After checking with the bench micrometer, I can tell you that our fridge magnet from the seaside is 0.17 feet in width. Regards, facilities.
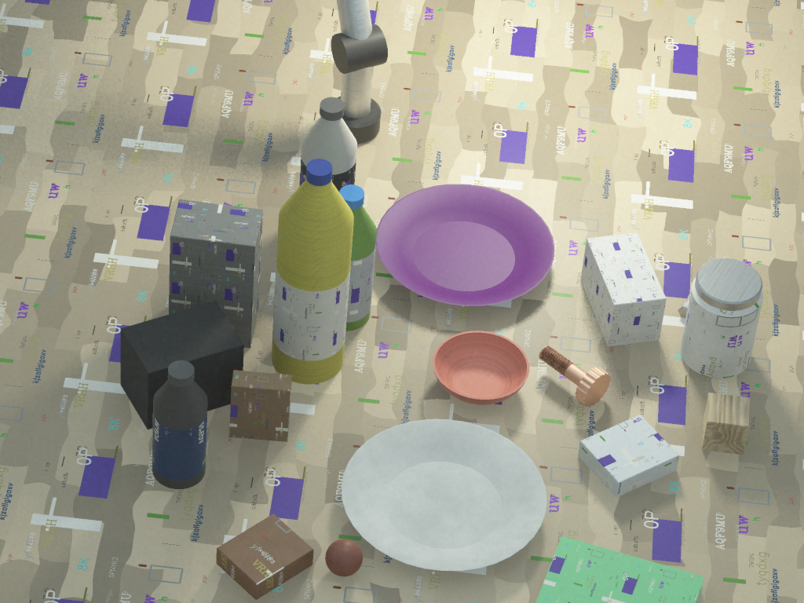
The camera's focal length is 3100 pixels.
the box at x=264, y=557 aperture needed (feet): 0.3
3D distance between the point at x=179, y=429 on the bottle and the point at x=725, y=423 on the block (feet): 2.1
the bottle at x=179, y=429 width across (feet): 0.2
